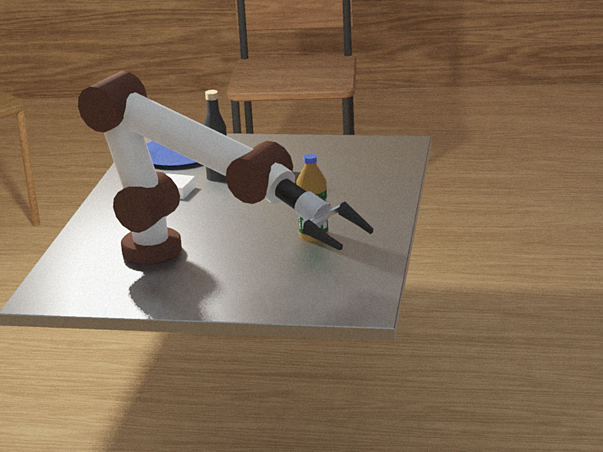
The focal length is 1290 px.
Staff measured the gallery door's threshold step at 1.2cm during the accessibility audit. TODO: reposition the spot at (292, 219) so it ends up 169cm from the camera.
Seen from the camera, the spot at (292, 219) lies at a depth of 306cm.
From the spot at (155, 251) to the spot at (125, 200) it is 13cm.
